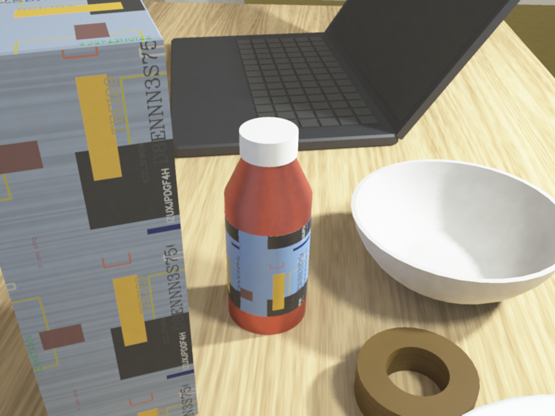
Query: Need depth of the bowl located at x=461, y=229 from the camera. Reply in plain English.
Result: 422 millimeters or so.
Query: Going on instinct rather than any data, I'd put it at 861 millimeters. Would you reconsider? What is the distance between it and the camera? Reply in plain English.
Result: That's 422 millimeters.
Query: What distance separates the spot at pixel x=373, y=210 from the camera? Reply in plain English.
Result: About 408 millimeters from the camera.
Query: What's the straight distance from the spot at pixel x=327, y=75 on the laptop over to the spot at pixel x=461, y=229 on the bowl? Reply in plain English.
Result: I get 295 millimeters.
